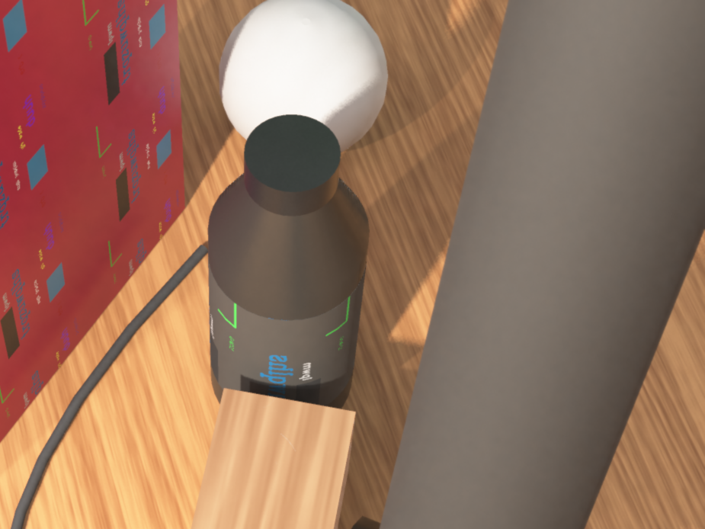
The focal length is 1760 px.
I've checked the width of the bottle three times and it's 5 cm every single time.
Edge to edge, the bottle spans 5 cm.
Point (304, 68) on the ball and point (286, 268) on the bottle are 12 cm apart.
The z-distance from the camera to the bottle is 55 cm.
